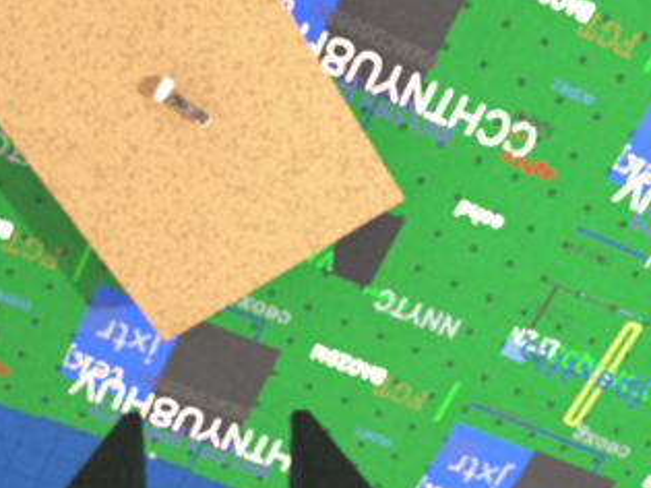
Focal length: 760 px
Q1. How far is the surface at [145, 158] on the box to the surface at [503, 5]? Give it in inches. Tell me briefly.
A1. Approximately 8.1 inches.

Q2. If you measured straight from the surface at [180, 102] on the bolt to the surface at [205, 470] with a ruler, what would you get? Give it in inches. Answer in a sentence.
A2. I'd say 10.1 inches.

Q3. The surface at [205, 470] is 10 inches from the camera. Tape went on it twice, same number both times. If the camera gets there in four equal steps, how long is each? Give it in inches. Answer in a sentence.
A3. That would be 2.5 inches.

